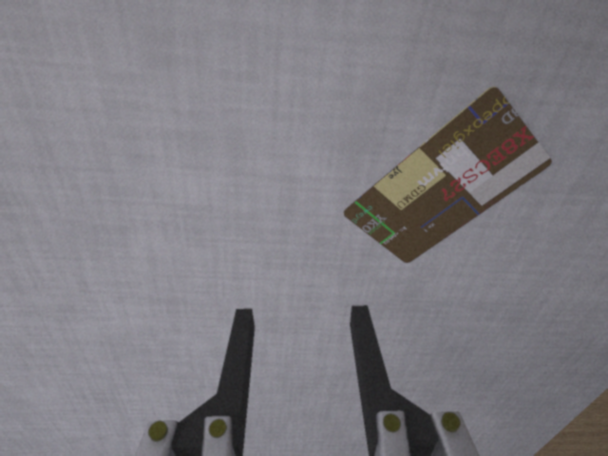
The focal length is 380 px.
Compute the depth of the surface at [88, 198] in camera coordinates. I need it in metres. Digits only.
0.179
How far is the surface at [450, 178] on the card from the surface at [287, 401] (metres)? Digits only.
0.222
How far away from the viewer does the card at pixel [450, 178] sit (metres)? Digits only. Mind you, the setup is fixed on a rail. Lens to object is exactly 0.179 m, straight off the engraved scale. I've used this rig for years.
0.179
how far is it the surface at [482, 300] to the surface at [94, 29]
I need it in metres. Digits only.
0.241
